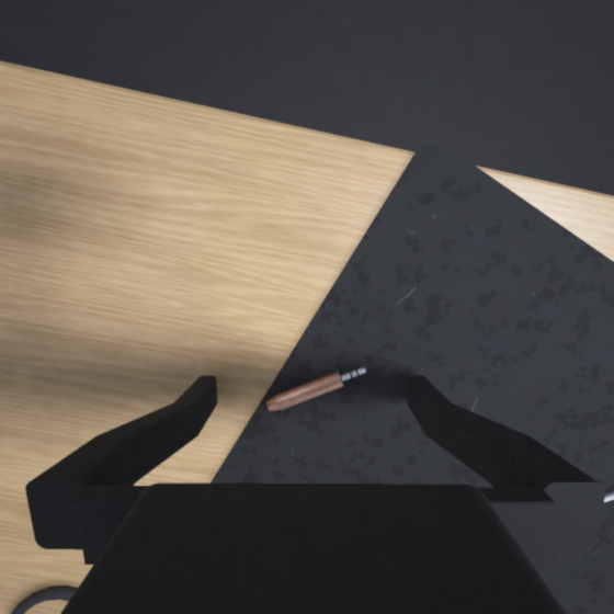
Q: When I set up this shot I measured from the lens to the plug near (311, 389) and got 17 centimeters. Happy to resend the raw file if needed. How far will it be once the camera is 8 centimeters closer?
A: 9 centimeters
